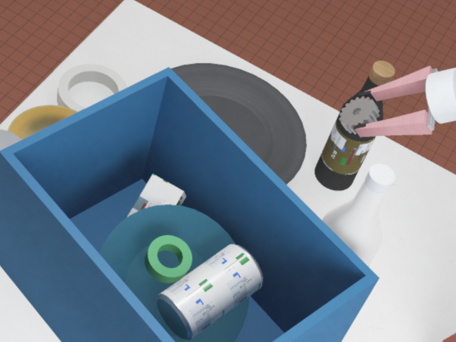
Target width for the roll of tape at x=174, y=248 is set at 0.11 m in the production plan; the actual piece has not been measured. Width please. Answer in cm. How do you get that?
Depth ≈ 130.5 cm
Endpoints: (148, 249), (187, 269)
Size in the image = √((187 - 148)² + (269 - 249)²) = 44 px
Focal length ≈ 1080 px
Physical size = depth × size in the image / focal length = 130.5 × 44 / 1080 = 5.3 cm
